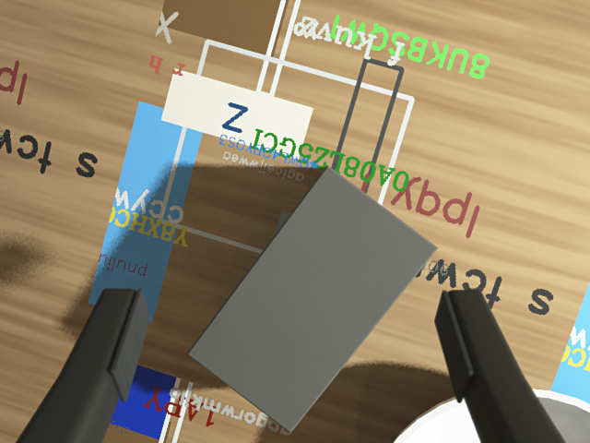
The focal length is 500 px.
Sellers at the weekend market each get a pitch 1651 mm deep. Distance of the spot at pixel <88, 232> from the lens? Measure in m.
0.253
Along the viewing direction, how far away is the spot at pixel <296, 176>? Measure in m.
0.241
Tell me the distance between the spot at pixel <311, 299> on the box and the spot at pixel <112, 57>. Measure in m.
0.155
